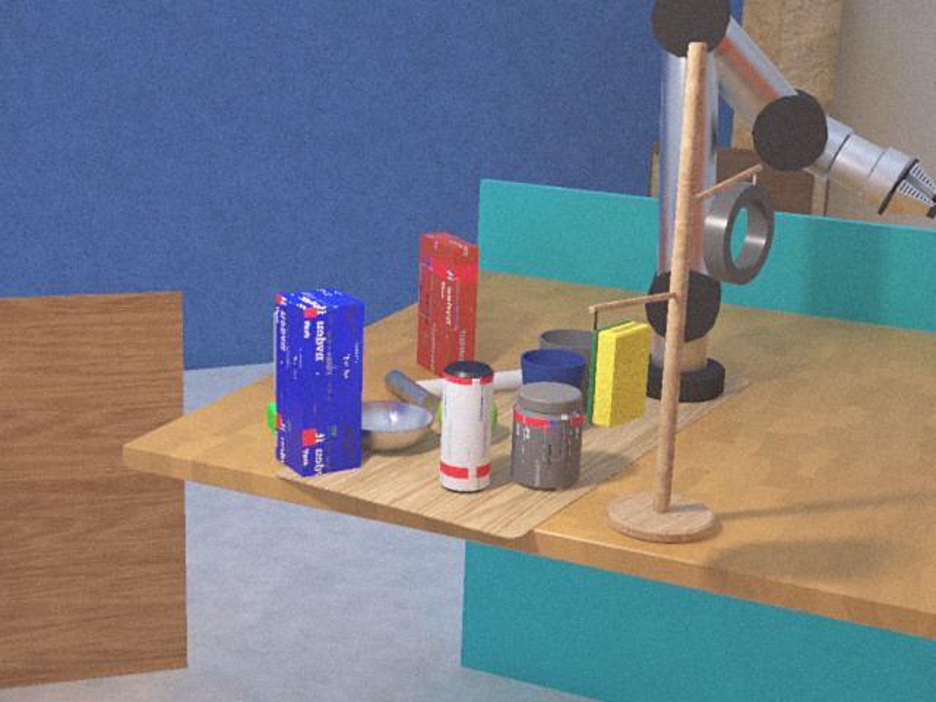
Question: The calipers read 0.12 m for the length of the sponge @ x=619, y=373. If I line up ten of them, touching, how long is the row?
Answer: Going by the figure you gave, it's 1.2 m.

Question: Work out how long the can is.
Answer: 0.17 m end to end.

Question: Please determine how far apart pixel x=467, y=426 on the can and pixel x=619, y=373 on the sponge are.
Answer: It comes to 0.31 m.

